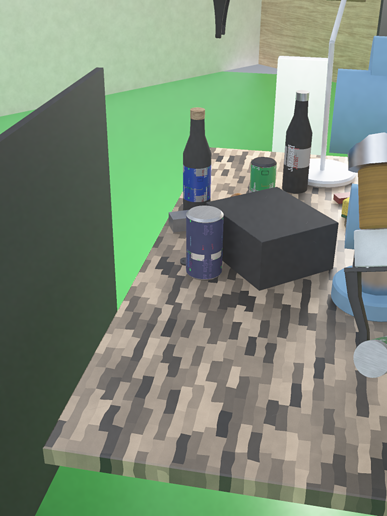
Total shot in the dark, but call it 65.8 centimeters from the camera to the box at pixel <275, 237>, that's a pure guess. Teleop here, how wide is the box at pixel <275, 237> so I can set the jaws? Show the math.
Depth ≈ 123.5 cm
Edges: (223, 249), (329, 217)
Size in the image = √((329 − 223)² + (249 − 217)²) = 111 px
Focal length ≈ 670 px
Physical size = depth × size in the image / focal length = 123.5 × 111 / 670 = 20.5 cm
